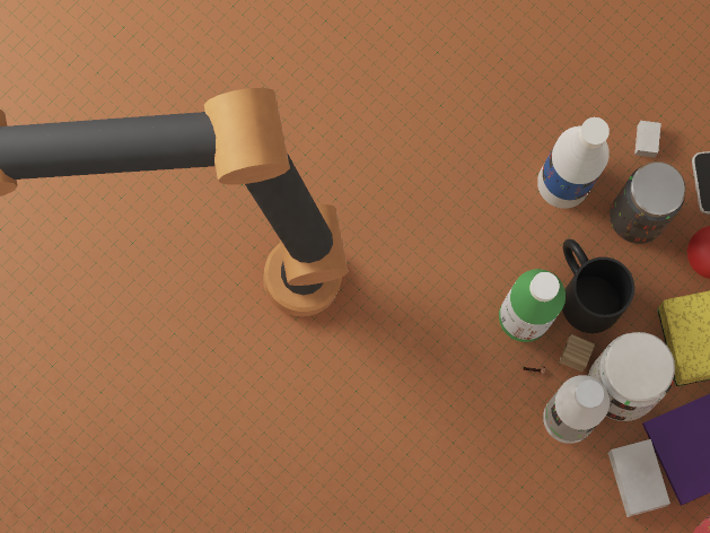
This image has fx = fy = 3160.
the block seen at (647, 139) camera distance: 3.6 metres.
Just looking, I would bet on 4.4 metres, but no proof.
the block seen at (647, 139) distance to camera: 3.6 metres.
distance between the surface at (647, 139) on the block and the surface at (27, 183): 0.7 metres.
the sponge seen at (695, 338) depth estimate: 3.5 metres.
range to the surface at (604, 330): 3.6 metres.
